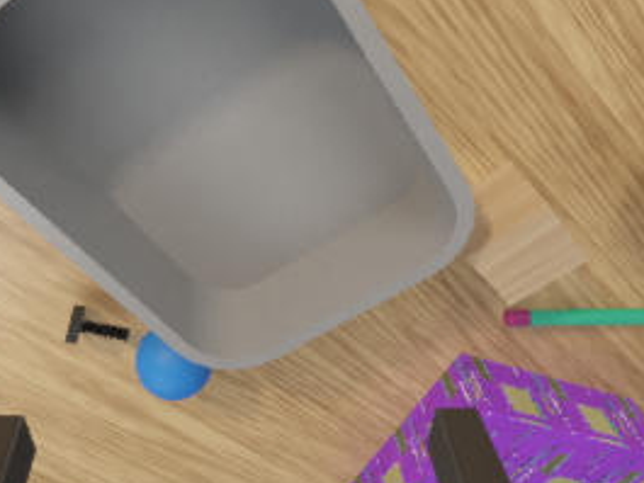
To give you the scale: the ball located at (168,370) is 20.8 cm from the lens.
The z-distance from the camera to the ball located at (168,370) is 20.8 cm.
